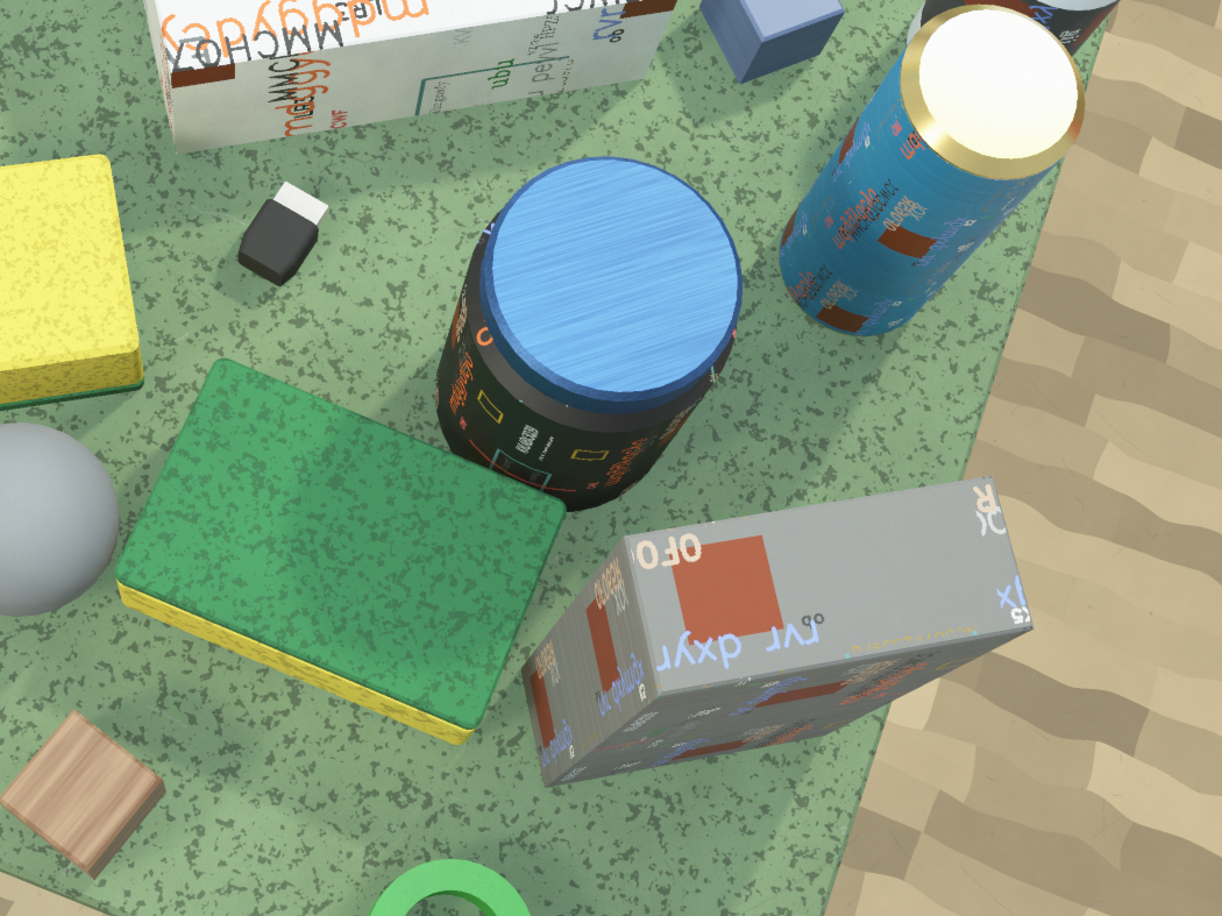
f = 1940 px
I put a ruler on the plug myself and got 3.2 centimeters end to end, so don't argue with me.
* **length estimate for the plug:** 3.2 centimeters
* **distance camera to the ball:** 54.4 centimeters
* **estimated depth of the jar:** 52.2 centimeters
